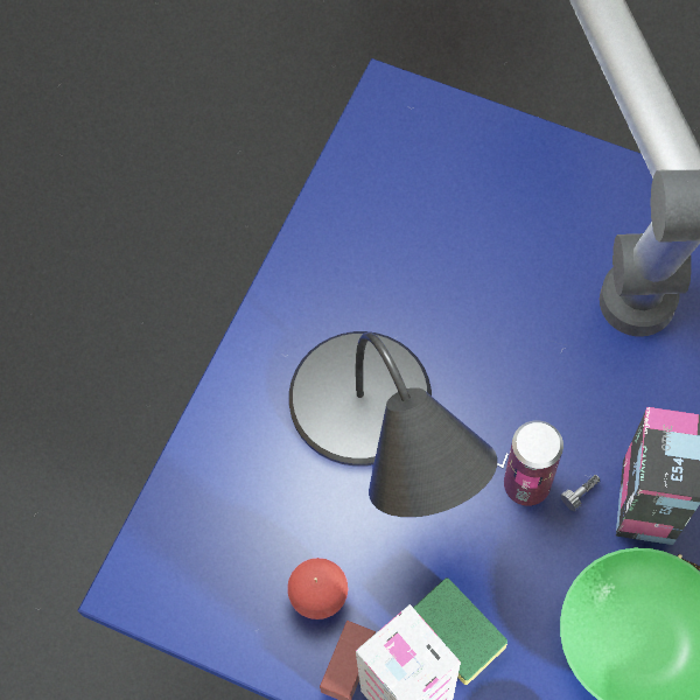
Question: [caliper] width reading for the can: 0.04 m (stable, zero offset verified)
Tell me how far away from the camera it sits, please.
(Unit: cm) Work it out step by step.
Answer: Physical size ≈ 4.0 cm (as stated)
Opposite edges: (509, 457), (555, 468)
Size in pixels = √((555 - 509)² + (468 - 457)²) = 47 px
Focal length ≈ 1350 px
Depth = focal length · physical size / size in pixels = 1350 · 4.0 / 47 = 114.9 cm
